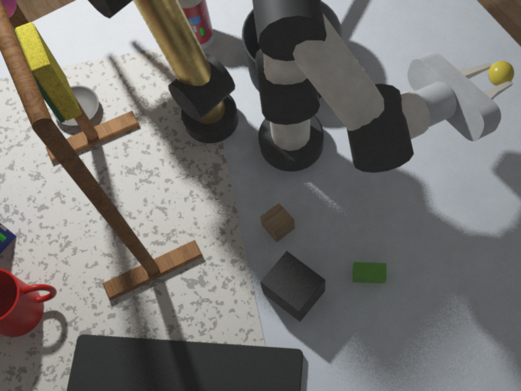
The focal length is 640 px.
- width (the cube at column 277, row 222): 4 centimeters
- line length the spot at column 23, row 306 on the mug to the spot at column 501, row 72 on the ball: 80 centimeters
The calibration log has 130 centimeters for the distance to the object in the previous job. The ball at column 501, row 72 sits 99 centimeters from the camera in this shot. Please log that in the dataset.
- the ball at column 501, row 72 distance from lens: 99 centimeters
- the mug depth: 94 centimeters
